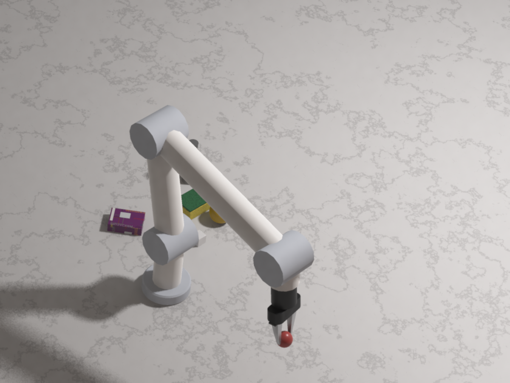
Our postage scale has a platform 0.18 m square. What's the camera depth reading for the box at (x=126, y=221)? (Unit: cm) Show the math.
Real size ≈ 9.7 cm
Edges: (108, 219), (143, 224)
Apparent size = √((143 - 108)² + (224 - 219)²) = 35 px
Focal length ≈ 1580 px
Distance = focal length · real size / apparent size = 1580 · 9.7 / 35 = 437.9 cm
